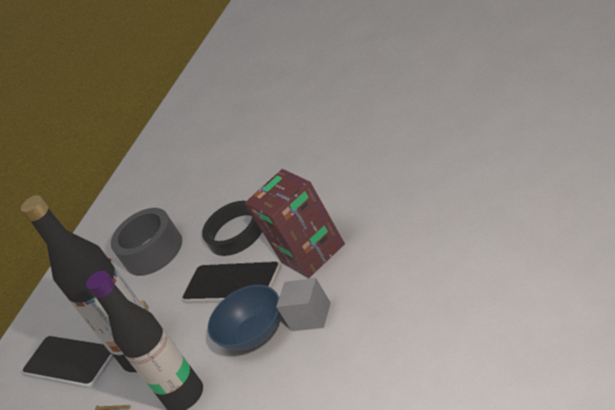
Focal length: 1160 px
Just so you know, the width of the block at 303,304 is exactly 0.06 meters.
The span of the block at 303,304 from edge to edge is 0.06 meters.
